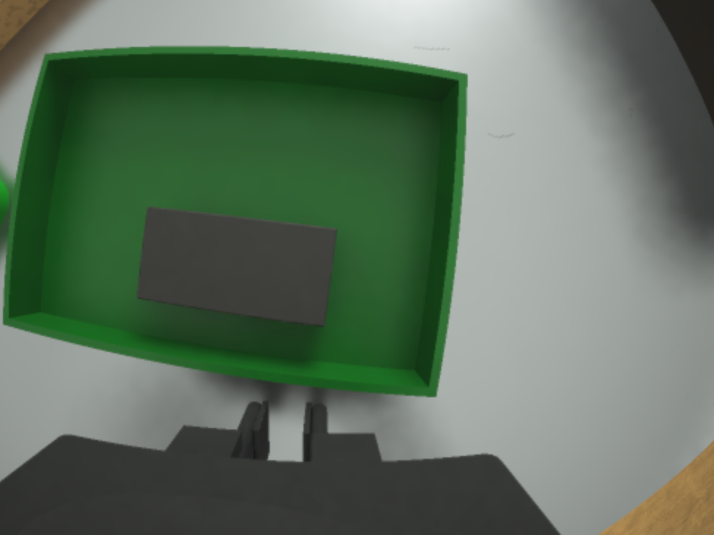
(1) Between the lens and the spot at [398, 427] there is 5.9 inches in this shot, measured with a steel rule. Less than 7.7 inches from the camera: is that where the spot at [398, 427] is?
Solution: yes
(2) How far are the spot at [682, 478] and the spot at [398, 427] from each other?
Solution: around 52 inches
